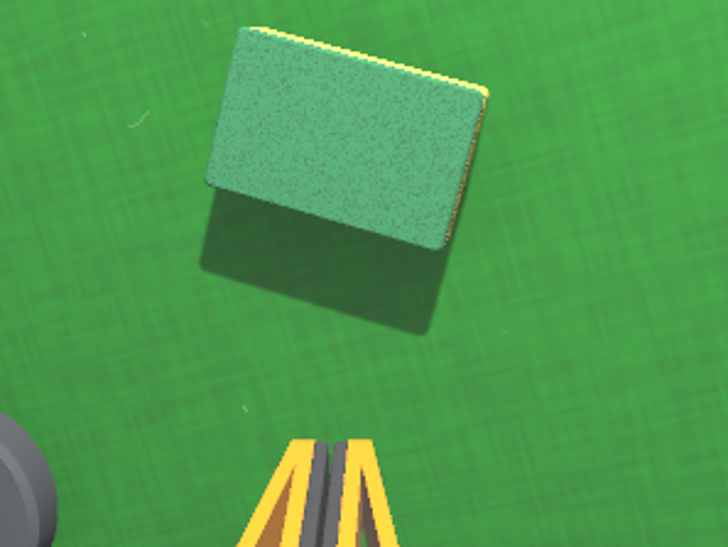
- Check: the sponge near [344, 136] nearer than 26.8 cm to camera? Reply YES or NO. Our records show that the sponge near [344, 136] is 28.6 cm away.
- NO.
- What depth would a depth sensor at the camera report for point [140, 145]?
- The depth is 31.7 cm.
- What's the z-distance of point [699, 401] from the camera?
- That's 30.2 cm.
